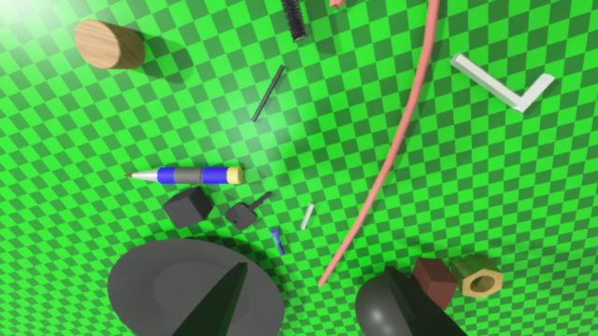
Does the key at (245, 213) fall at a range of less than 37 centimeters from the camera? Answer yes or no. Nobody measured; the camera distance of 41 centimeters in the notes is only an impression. Yes
